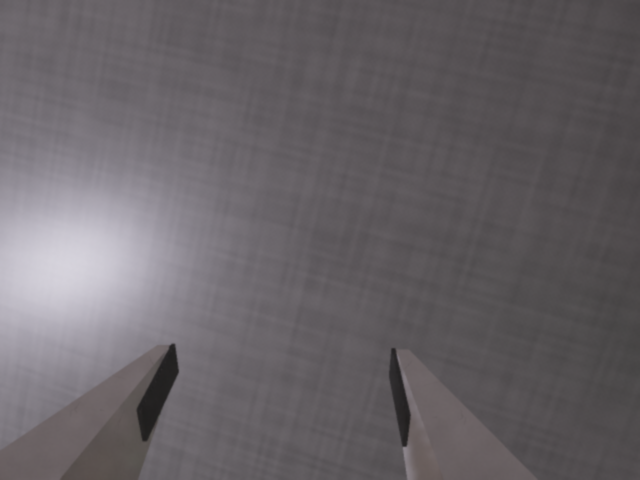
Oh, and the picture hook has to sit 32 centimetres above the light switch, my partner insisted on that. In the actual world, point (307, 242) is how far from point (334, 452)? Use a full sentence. The Euclidean distance from point (307, 242) to point (334, 452) measures 11 centimetres.
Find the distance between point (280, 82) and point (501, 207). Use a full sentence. Point (280, 82) and point (501, 207) are 12 centimetres apart.
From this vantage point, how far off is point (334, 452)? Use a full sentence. Point (334, 452) sits 24 centimetres from the camera.
